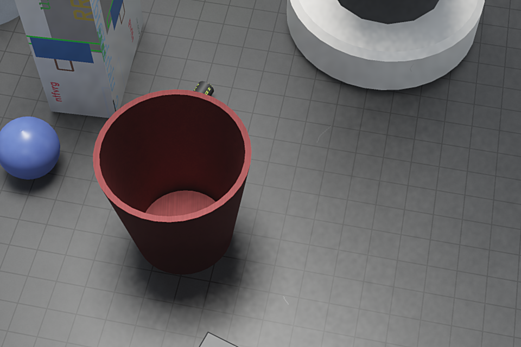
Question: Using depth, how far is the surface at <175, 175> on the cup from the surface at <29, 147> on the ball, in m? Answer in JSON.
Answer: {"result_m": 0.081}

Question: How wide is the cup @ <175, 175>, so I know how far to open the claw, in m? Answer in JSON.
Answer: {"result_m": 0.073}

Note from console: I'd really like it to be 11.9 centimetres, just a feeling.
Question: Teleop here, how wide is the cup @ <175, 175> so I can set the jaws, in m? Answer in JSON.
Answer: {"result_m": 0.073}

